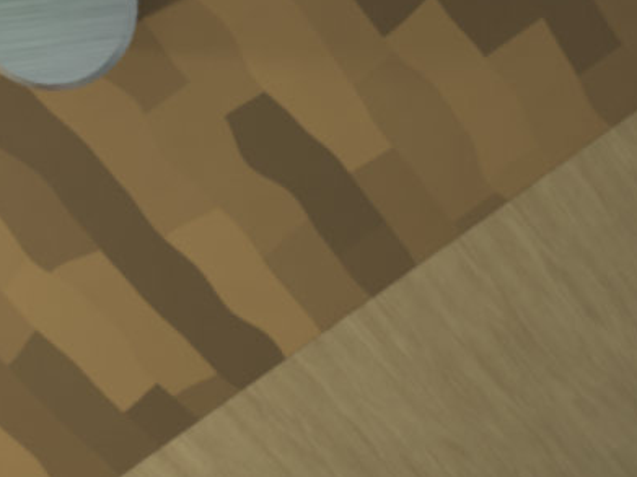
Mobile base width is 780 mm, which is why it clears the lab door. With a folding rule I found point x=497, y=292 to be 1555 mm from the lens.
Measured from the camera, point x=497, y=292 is 1555 mm away.
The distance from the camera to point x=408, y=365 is 1587 mm.
